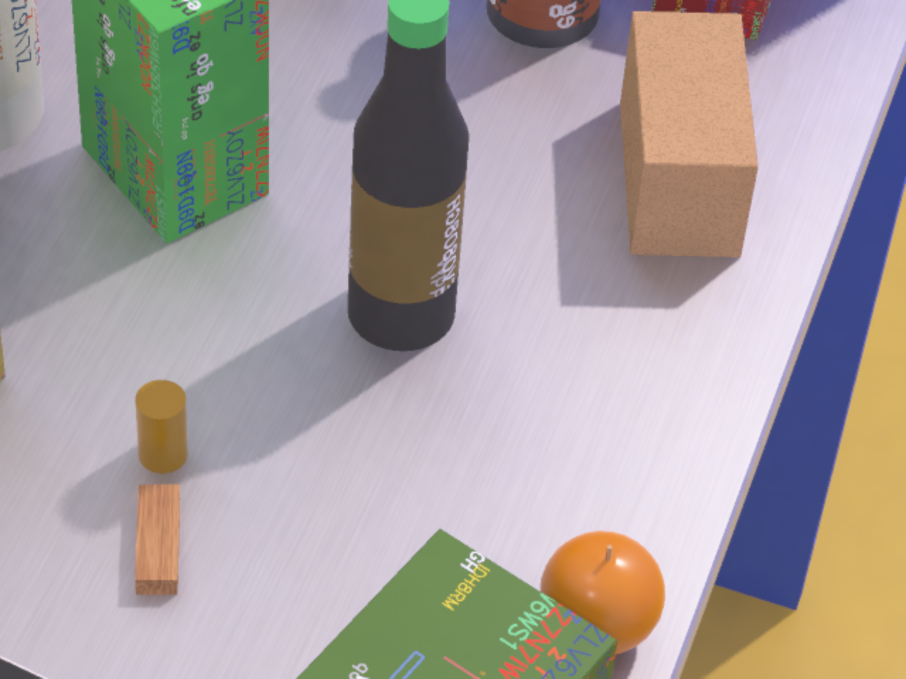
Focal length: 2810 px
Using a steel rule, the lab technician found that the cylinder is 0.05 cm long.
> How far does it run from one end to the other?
That 0.05 cm doesn't fit this picture. I'd estimate 0.05 m.
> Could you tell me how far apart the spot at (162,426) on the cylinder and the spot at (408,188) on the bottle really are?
0.18 m.
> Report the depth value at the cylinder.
1.45 m.
